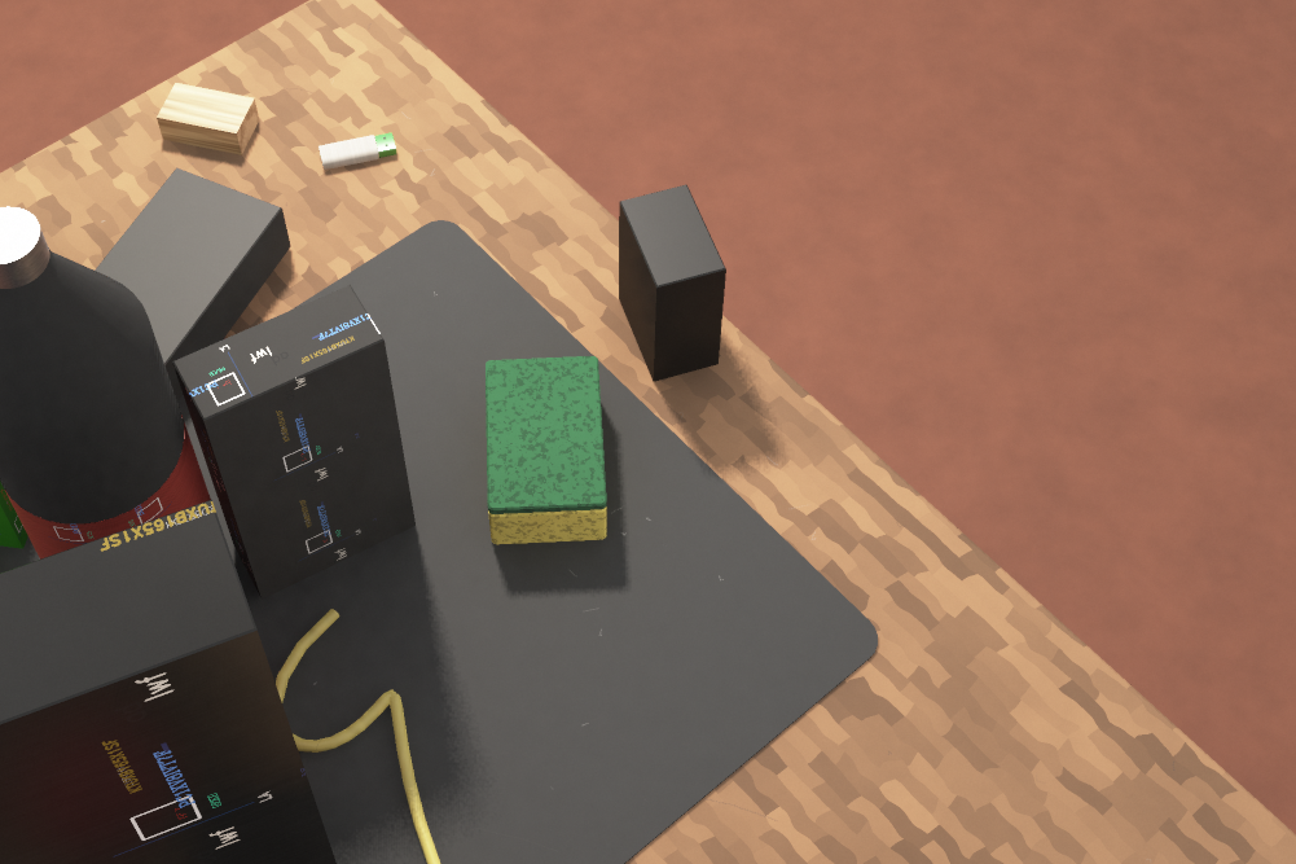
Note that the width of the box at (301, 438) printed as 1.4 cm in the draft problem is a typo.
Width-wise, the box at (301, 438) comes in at 9.7 cm.
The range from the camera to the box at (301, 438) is 90.6 cm.
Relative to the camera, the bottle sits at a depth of 78.1 cm.
